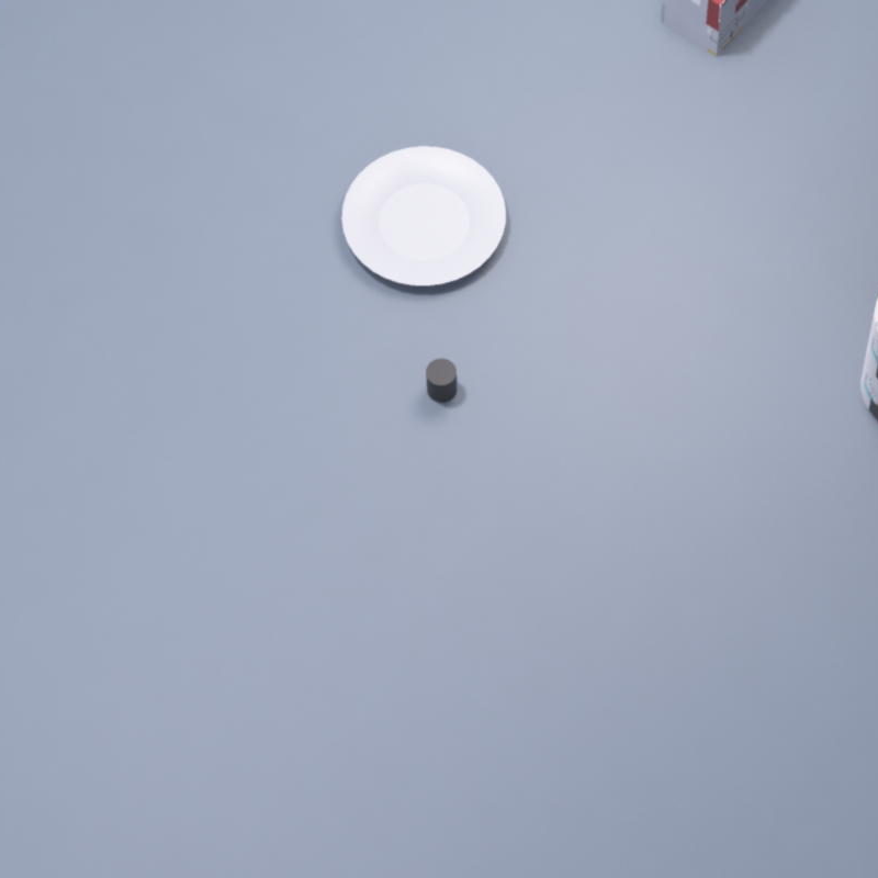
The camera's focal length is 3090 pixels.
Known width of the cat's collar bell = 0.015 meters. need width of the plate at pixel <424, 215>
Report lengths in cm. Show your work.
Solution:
Distance from the camera: about 264.8 cm
Edge pixels: (342, 216), (505, 216)
Size in the image = 505 - 342 = 163 px
Physical size = distance from the camera * size in the image / focal length = 264.8 * 163 / 3090 = 14.0 cm
